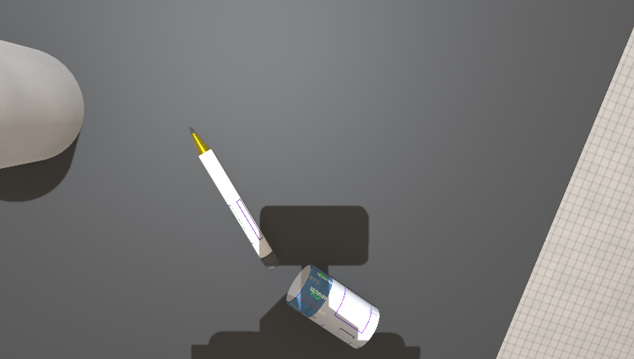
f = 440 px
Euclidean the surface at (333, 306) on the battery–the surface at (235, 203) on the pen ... 99 mm
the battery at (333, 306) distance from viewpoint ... 301 mm
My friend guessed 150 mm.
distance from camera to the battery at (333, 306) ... 301 mm
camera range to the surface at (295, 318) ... 334 mm
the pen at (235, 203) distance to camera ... 306 mm
